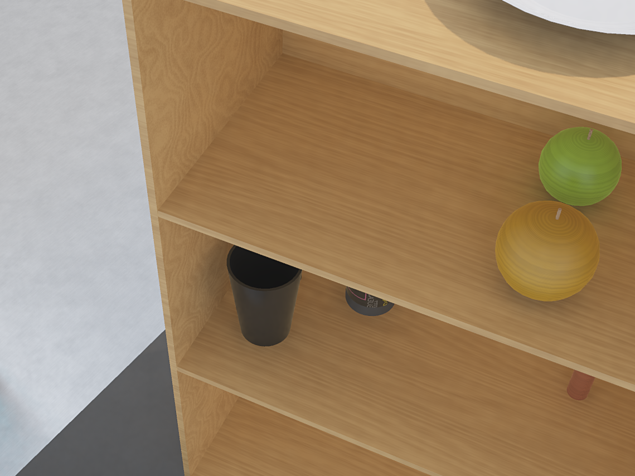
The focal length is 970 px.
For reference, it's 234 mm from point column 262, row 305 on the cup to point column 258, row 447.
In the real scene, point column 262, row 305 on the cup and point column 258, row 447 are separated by 234 mm, point to point.
